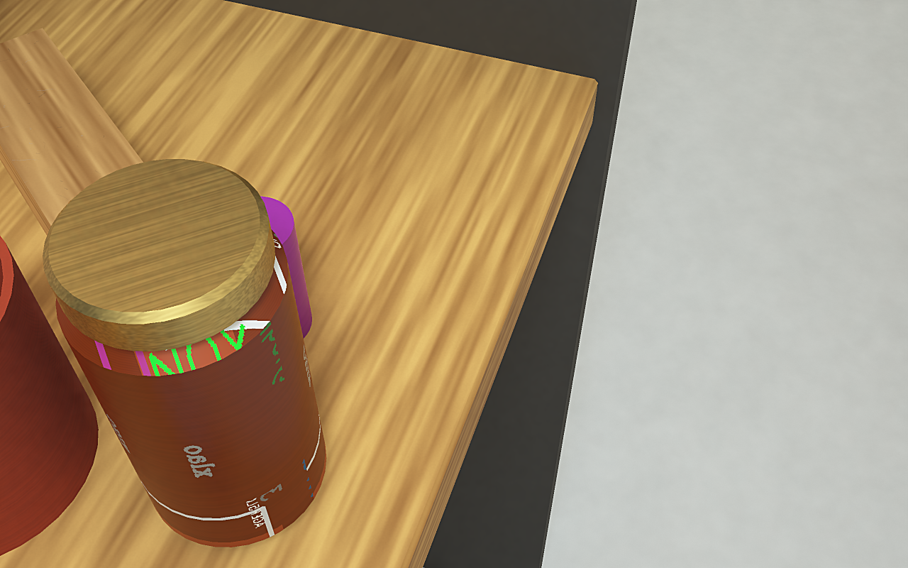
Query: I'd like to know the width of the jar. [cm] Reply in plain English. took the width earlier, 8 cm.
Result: You said it's 8 cm.
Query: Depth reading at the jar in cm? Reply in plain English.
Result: That's 33 cm.
